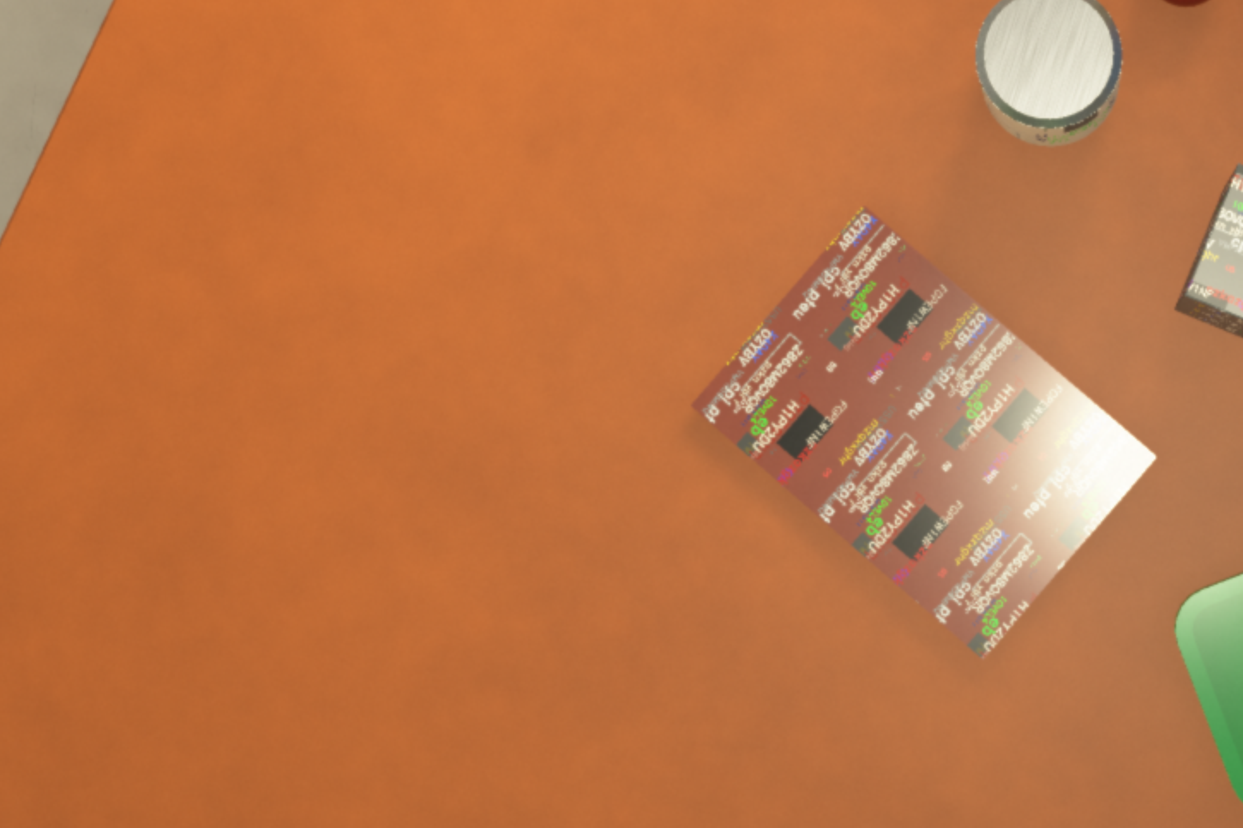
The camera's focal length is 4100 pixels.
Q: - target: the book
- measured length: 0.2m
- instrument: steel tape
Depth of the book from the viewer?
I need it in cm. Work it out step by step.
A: Physical size ~ 20.0 cm (from the question)
Endpoints: (777, 305), (1068, 557)
Size in pixels = sqrt((1068 - 777)**2 + (557 - 305)**2) = 385 px
Depth = focal length * physical size / size in pixels = 4100 * 20.0 / 385 = 213.0 cm
